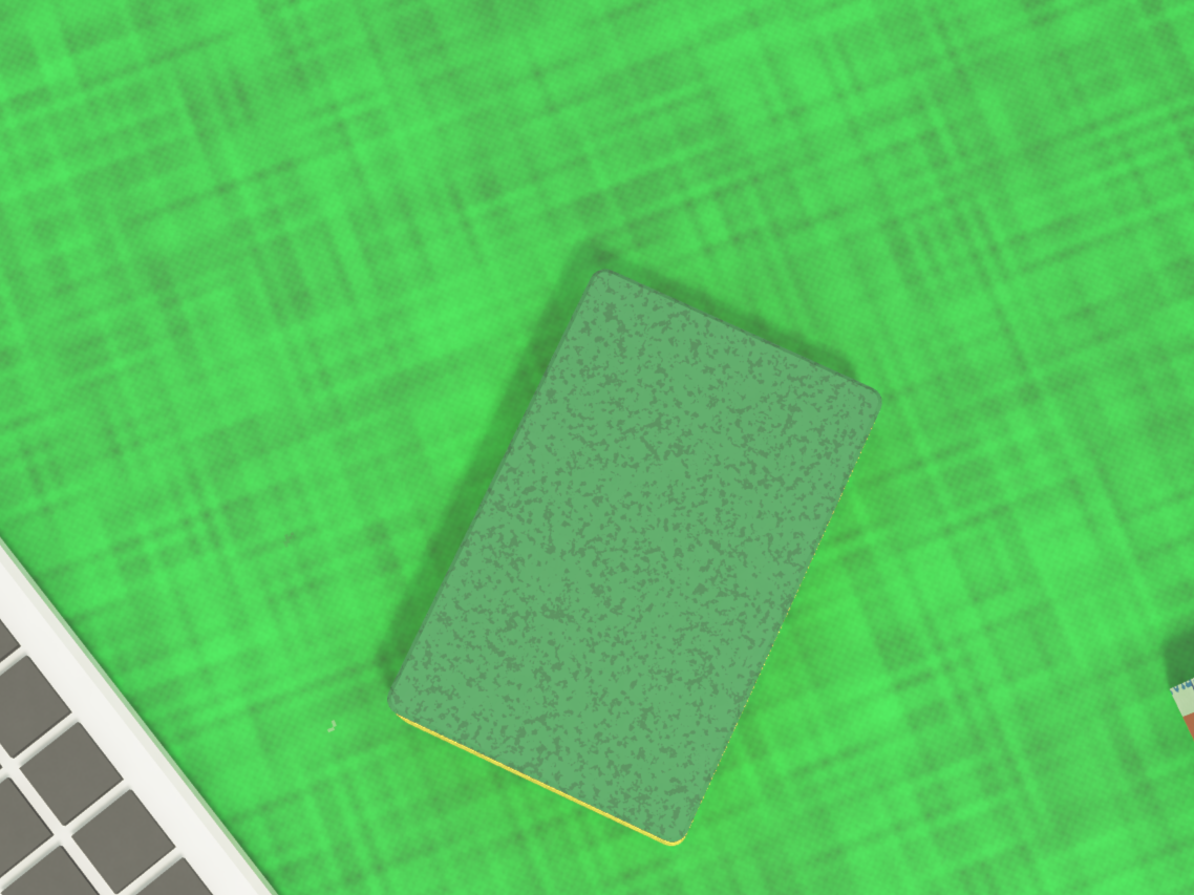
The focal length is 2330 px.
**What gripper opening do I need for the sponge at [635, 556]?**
Just about 7.1 cm.

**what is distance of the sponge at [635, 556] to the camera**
I'd estimate 50.9 cm.

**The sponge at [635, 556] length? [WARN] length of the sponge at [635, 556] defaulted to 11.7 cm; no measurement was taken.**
Looks like 11 cm.

